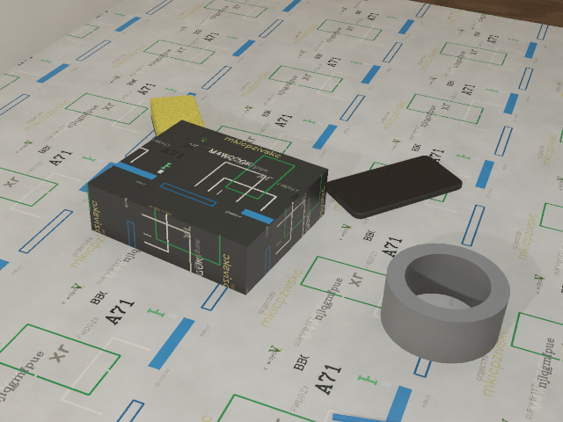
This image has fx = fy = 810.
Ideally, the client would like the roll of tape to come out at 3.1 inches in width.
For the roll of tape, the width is 4.1 inches.
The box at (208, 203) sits 30.7 inches from the camera.
